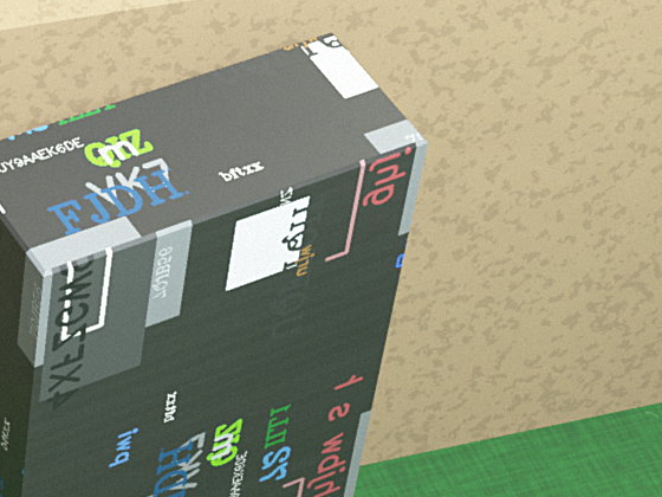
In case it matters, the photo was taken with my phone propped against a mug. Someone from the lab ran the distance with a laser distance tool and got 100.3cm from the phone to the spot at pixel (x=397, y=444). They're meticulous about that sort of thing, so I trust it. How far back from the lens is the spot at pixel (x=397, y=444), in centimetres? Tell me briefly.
The distance between the lens and the spot at pixel (x=397, y=444) is 100.3cm.
